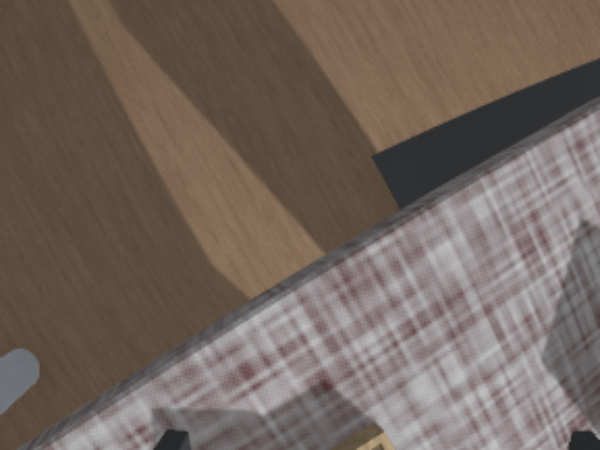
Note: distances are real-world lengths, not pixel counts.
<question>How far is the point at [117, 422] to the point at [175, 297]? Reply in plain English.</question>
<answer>Straight-line distance, the point at [117, 422] to the point at [175, 297]: 95 cm.</answer>
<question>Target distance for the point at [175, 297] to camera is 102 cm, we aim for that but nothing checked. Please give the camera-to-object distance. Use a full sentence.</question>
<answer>In camera coordinates, the point at [175, 297] has a depth of 111 cm.</answer>
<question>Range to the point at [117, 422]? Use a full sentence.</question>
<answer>The point at [117, 422] has a depth from the camera of 18 cm.</answer>
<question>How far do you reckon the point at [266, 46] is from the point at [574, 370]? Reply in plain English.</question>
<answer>Straight-line distance, the point at [266, 46] to the point at [574, 370]: 108 cm.</answer>
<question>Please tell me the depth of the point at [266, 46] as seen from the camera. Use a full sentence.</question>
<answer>The distance between the lens and the point at [266, 46] is 116 cm.</answer>
